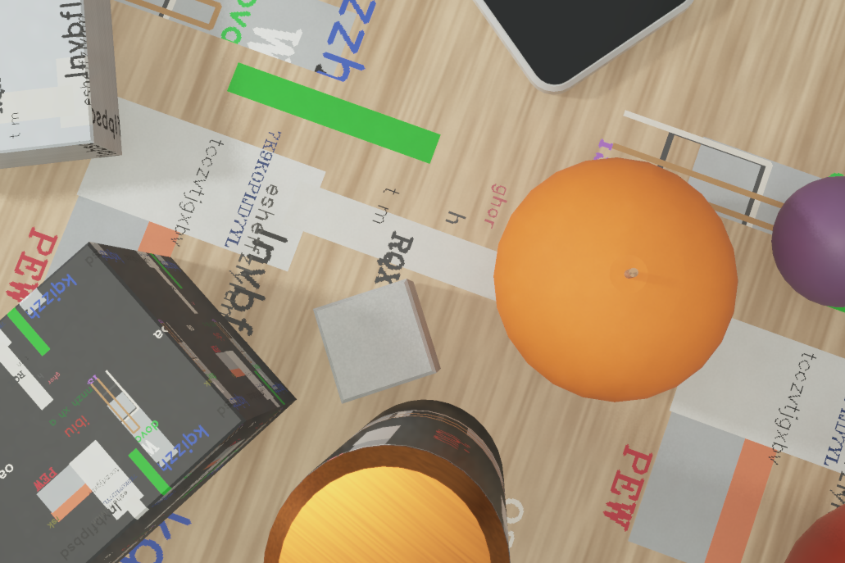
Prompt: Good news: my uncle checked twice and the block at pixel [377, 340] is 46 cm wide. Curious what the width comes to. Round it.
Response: 46 cm can't be right. It looks like about 3 cm.

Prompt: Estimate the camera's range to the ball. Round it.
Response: about 32 cm

